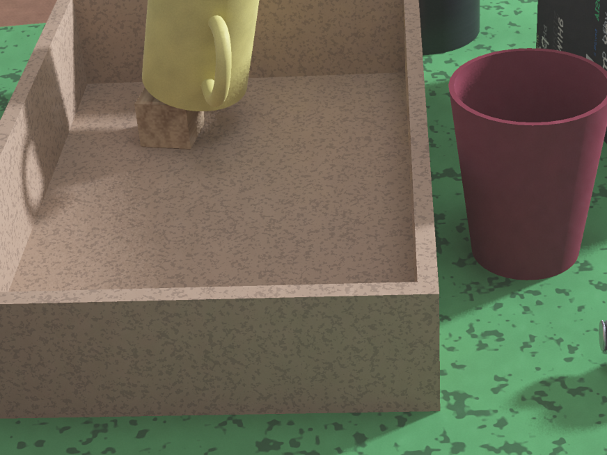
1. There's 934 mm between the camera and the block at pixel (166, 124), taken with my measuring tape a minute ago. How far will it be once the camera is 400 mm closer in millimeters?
534 mm.
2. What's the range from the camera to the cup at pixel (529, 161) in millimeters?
738 mm.
